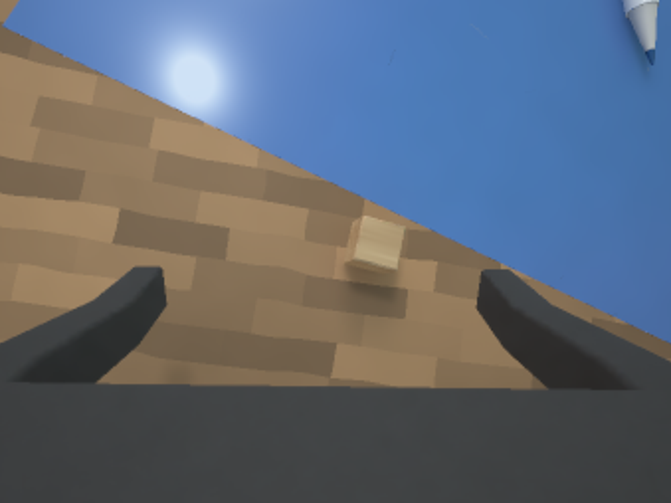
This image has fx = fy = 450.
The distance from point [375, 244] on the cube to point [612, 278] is 5.1 inches.
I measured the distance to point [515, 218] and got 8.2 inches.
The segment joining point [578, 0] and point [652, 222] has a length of 4.6 inches.
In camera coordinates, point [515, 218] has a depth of 8.2 inches.
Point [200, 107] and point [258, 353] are 4.1 inches apart.
